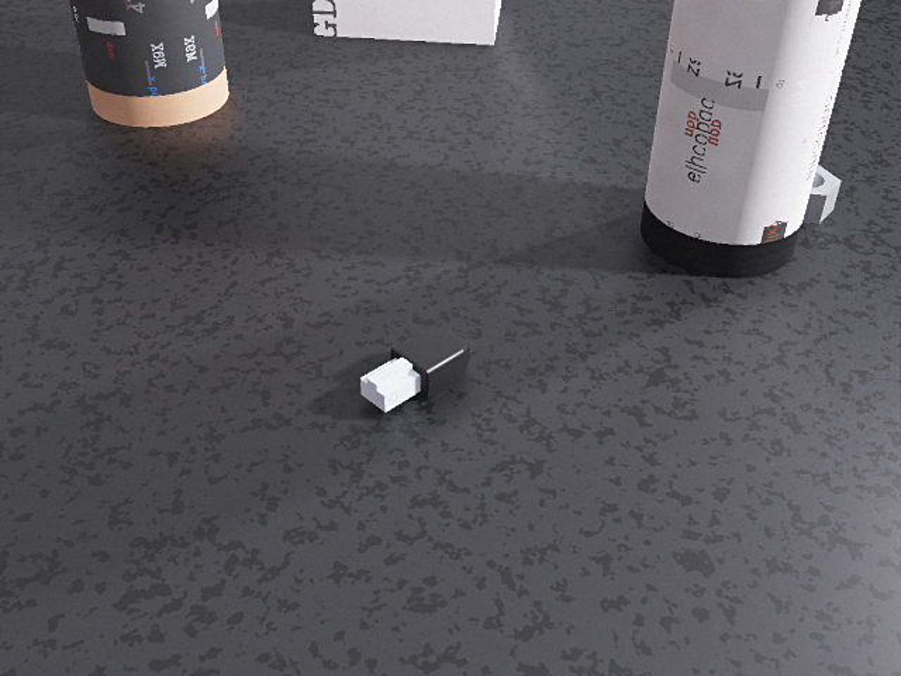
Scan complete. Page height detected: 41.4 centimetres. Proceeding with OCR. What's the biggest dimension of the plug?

3.8 centimetres

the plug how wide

1.9 centimetres

